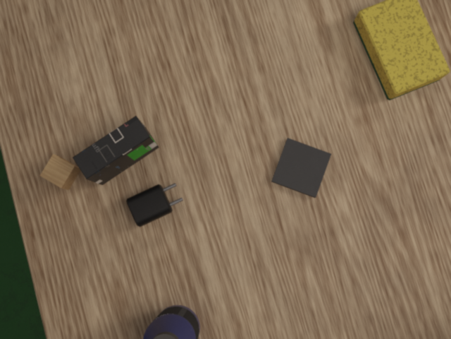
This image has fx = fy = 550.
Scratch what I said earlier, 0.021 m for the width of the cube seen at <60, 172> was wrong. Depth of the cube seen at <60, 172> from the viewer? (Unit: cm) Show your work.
Real span ≈ 3.8 cm
Edge pixels: (46, 164), (74, 180)
Span in pixels = √((74 - 46)² + (180 - 164)²) = 32 px
Distance = focal length · real span / span in pixels = 550 · 3.8 / 32 = 65.3 cm
